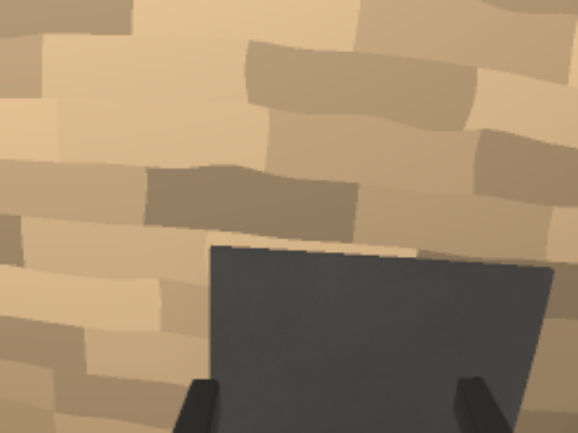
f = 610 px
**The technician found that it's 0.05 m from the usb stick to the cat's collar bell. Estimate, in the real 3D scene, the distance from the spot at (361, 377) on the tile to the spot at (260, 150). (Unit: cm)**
~7.3 centimeters

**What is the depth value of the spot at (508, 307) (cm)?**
~16.7 centimeters

